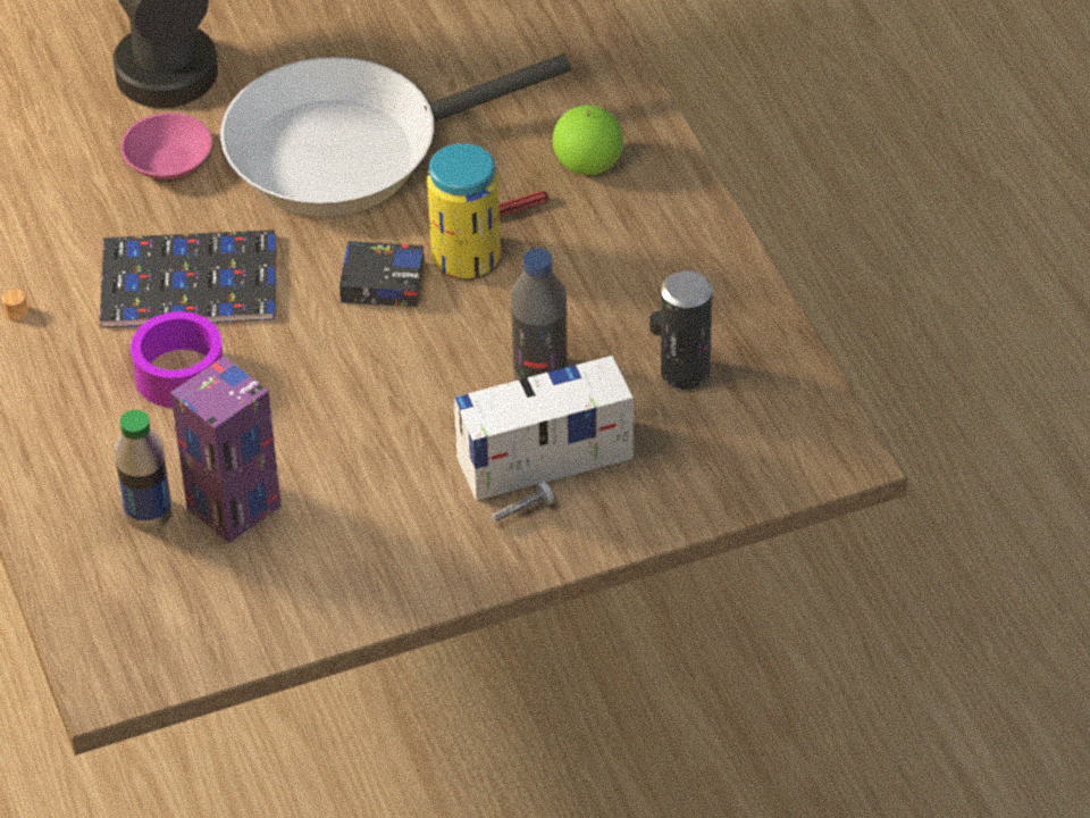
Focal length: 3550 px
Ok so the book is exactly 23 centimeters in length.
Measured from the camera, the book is 474 centimeters away.
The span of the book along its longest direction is 23 centimeters.
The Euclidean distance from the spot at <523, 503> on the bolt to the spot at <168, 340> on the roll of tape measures 55 centimeters.
